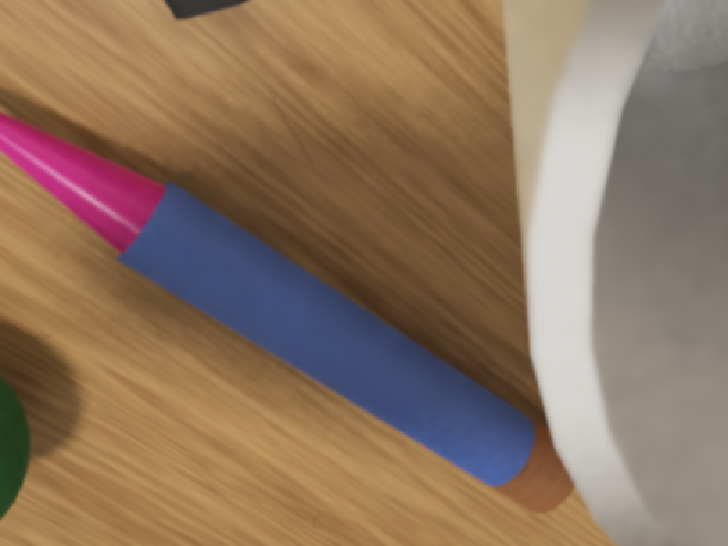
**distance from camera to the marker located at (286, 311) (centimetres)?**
14.2 cm

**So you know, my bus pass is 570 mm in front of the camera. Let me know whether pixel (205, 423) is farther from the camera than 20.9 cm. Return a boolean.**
False

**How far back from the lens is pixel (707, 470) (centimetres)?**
6.3 cm

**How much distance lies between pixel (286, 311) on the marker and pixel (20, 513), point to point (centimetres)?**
9.4 cm

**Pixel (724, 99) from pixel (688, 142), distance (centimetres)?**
1.4 cm

